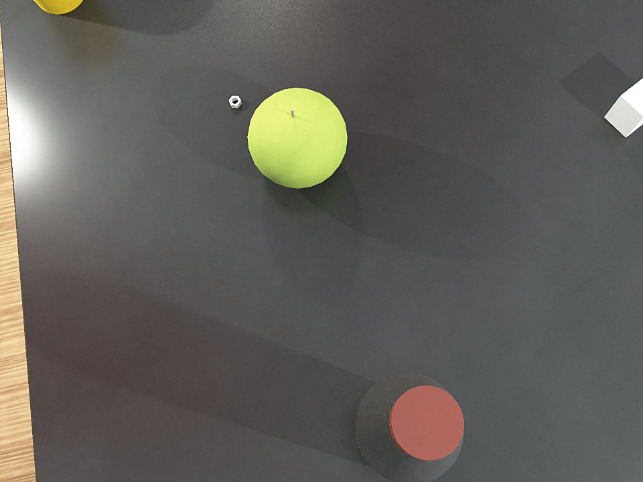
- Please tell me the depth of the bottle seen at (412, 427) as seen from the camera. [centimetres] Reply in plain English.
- Its depth is about 26.2 cm.
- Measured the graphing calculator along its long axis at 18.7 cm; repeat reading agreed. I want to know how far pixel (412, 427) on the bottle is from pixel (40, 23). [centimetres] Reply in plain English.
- It comes to 55.1 cm.
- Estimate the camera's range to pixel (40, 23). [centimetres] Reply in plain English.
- Around 61.3 cm.
